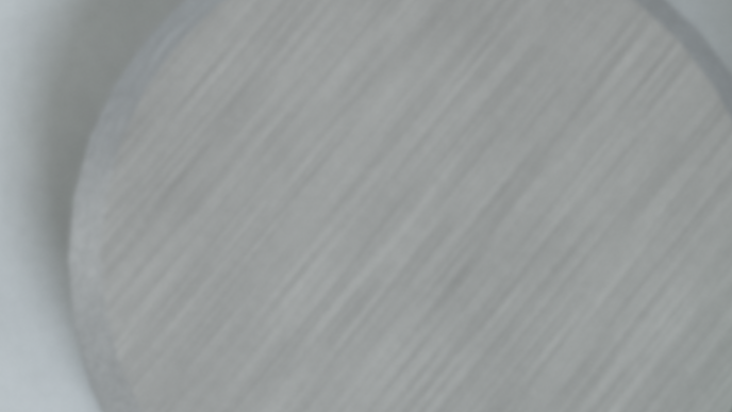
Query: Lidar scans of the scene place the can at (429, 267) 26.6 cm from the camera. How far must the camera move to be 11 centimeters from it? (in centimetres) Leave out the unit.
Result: 15.6
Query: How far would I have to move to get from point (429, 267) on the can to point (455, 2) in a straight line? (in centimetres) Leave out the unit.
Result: 3.2
